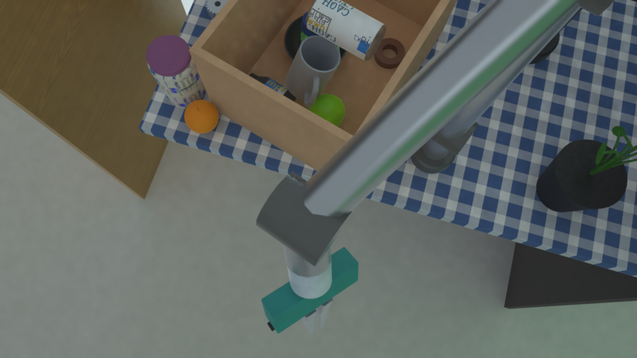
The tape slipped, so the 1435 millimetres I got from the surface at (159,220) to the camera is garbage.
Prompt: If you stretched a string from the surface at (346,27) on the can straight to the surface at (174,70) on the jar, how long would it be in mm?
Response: I'd say 298 millimetres.

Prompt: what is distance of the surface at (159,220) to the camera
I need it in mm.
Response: About 1762 millimetres from the camera.

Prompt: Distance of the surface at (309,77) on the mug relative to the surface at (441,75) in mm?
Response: roughly 466 millimetres

